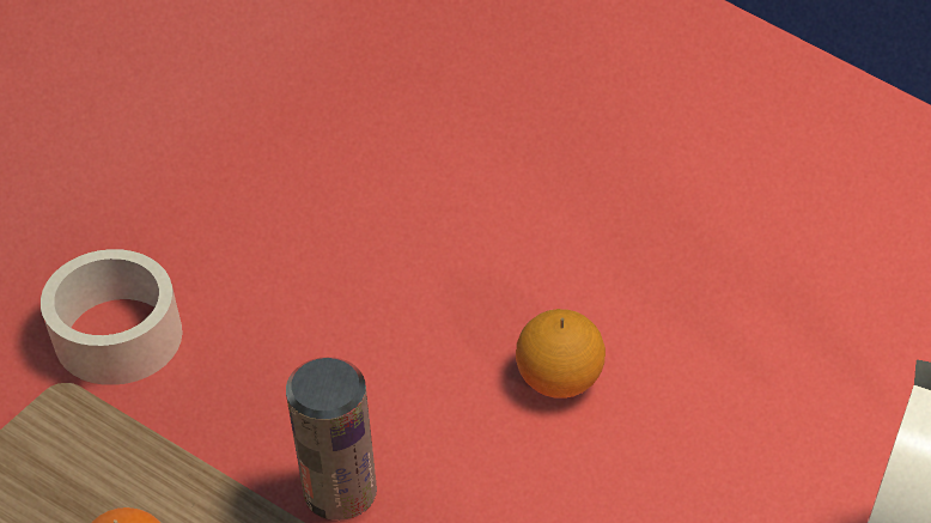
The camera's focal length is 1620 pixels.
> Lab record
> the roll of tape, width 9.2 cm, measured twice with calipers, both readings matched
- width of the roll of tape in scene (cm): 9.2
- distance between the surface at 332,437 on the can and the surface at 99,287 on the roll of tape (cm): 30.1
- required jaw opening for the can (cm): 5.1
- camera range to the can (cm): 109.7
